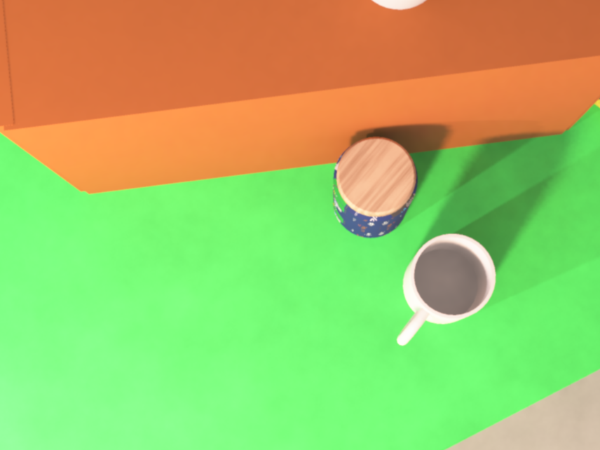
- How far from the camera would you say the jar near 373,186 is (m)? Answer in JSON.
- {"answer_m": 0.982}
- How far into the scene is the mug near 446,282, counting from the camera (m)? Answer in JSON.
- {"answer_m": 1.118}
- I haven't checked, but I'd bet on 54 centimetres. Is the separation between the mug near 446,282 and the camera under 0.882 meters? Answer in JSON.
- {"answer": false}
